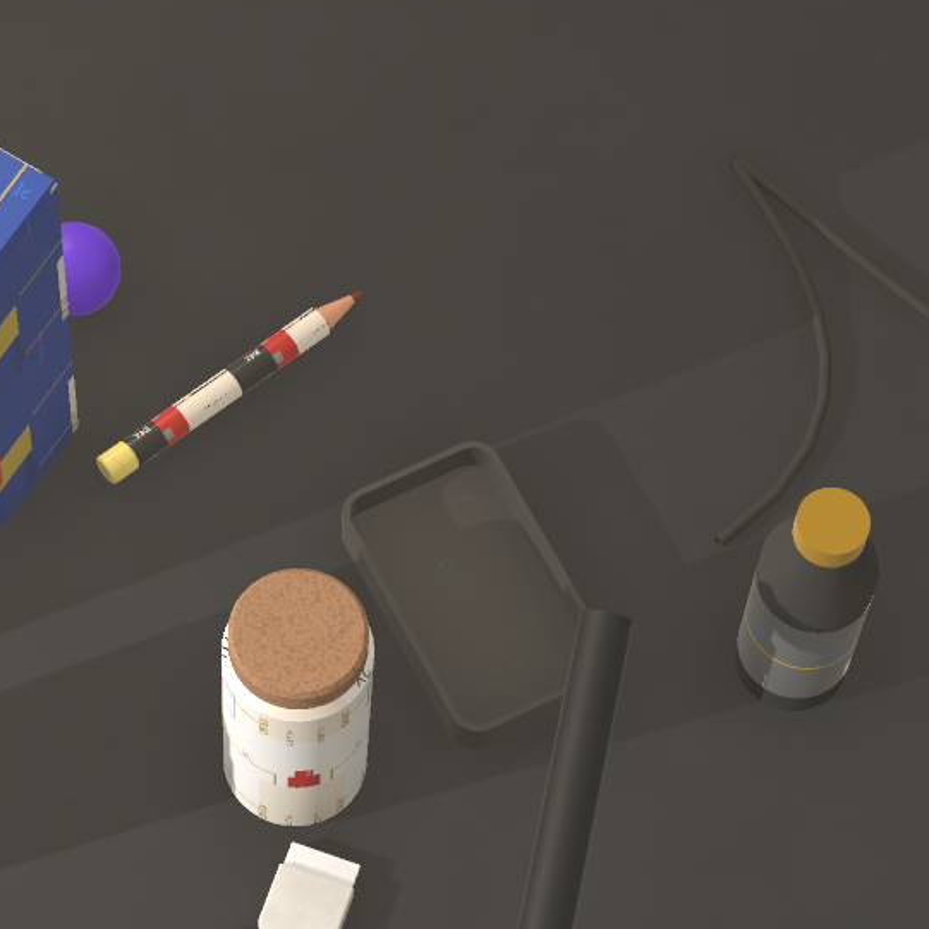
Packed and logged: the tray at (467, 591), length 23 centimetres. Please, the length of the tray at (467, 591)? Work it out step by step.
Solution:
True size ≈ 23.0 cm (as stated)
So the length is 23.0 cm.
